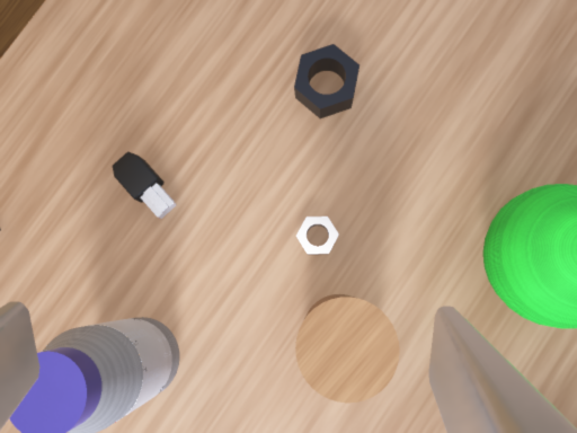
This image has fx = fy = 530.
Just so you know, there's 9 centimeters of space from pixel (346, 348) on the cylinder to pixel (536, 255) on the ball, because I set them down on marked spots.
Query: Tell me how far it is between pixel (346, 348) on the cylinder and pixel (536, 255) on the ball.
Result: 9 centimeters.
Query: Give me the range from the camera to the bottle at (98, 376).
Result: 19 centimeters.
